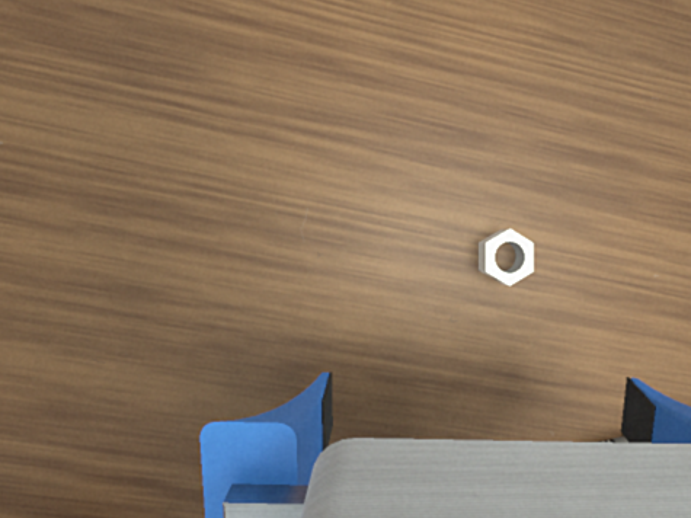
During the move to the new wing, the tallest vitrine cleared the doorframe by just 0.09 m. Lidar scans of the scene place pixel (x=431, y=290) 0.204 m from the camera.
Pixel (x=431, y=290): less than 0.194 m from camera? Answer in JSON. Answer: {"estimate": false}
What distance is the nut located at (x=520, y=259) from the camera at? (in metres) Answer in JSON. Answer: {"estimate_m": 0.2}
